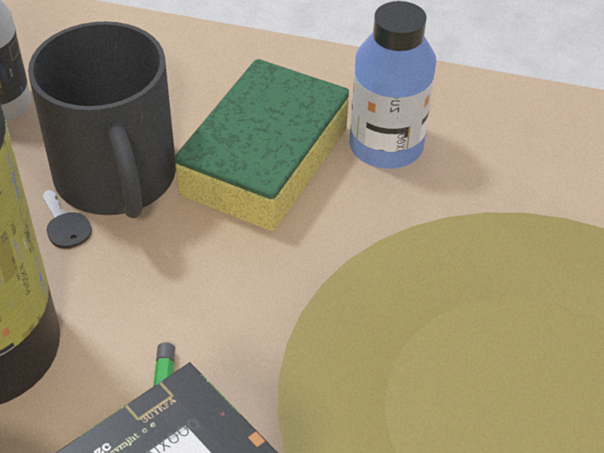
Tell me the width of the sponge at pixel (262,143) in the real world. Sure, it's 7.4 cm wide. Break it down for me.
Physical size = 7.4 cm (given)
So the width is 7.4 cm.
